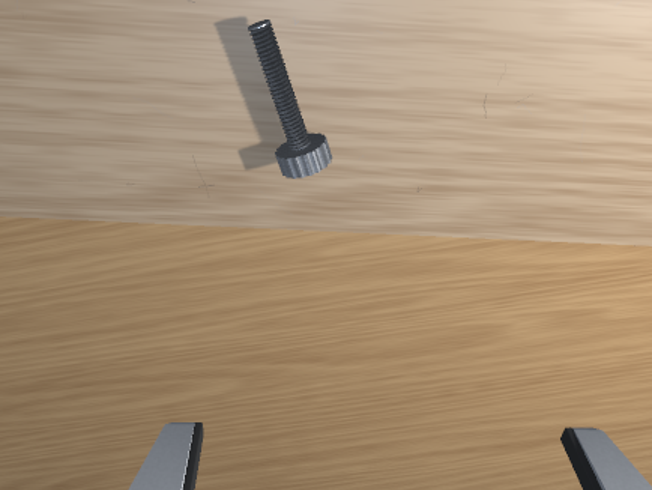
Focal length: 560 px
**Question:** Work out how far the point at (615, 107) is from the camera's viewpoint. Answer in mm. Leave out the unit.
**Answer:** 309

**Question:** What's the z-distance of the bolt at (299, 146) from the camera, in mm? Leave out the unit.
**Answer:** 289

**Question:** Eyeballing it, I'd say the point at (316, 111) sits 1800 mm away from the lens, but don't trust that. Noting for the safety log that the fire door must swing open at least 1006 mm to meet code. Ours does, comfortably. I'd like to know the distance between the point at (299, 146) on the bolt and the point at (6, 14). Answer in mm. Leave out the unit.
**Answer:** 157

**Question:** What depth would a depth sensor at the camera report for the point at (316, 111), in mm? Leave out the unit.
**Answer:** 300

